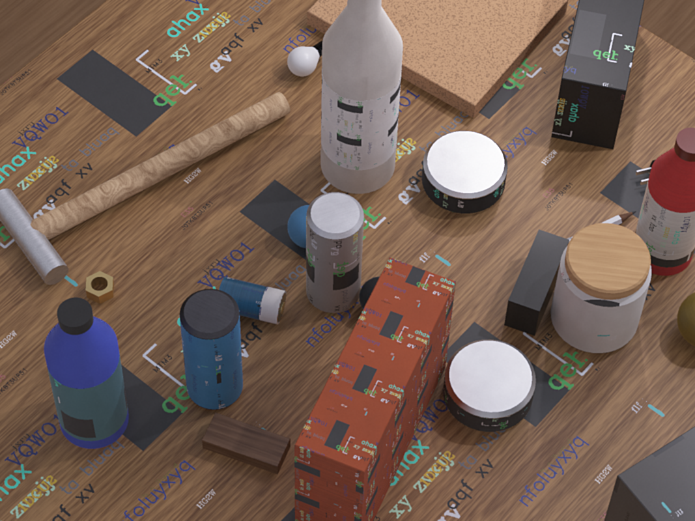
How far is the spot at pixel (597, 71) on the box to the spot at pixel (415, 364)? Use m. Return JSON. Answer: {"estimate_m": 0.4}
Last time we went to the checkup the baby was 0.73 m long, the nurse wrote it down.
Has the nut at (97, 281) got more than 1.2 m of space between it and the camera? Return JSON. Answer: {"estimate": true}
